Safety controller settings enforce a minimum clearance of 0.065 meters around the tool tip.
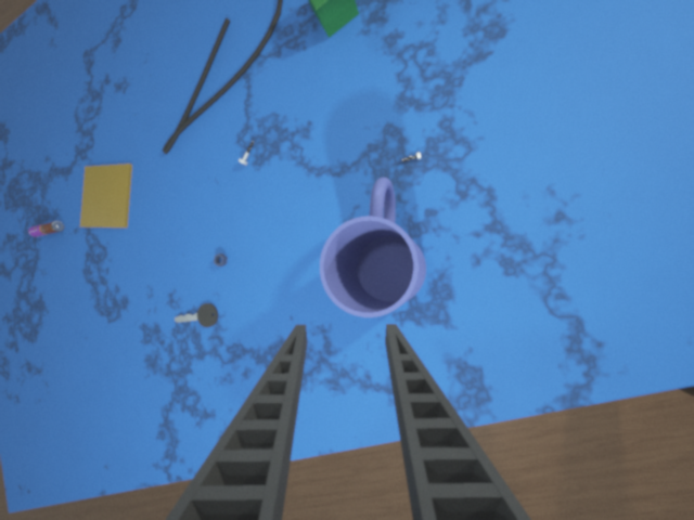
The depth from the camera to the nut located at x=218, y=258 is 0.345 meters.
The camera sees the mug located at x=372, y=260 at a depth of 0.29 meters.
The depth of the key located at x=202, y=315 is 0.348 meters.
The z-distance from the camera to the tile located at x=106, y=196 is 0.4 meters.
